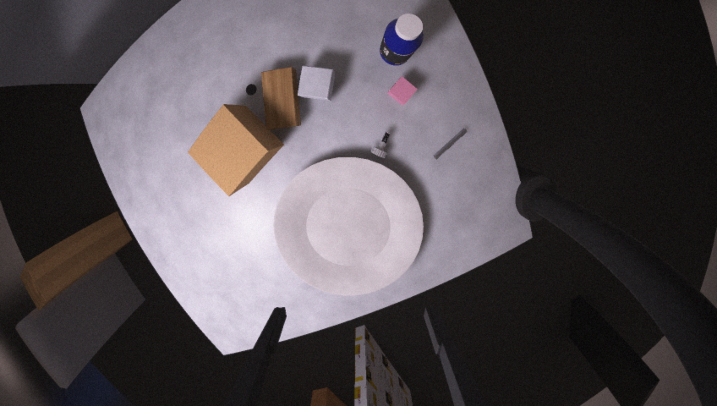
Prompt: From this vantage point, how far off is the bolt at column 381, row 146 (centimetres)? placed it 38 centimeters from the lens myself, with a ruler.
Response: 38 centimeters.

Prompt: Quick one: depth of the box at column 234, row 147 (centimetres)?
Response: Around 31.8 centimeters.

